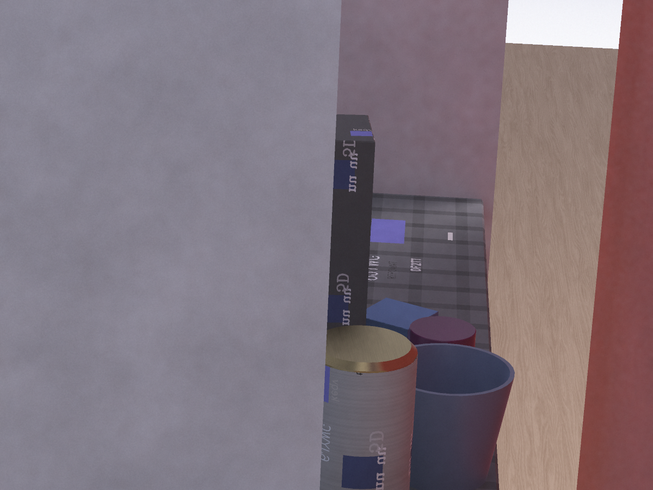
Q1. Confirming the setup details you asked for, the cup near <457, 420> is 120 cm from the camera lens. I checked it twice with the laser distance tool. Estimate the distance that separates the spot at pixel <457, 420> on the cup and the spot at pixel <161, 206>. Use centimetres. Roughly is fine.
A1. ~29 cm

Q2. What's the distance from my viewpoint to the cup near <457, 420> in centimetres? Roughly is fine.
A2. 120 cm

